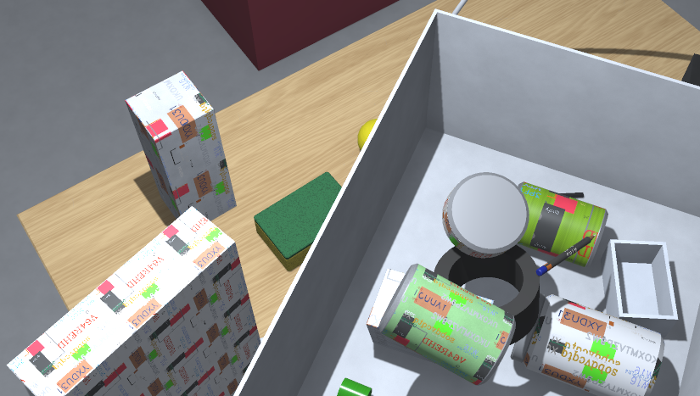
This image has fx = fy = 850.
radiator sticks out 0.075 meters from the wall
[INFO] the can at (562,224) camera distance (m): 0.99
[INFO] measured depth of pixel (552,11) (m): 1.275
